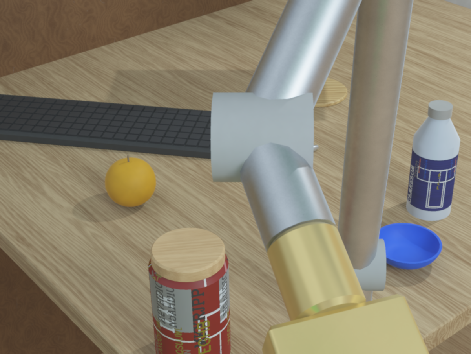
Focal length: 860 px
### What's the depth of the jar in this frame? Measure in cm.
83.3

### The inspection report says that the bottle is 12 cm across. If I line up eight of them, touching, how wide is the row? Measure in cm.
96

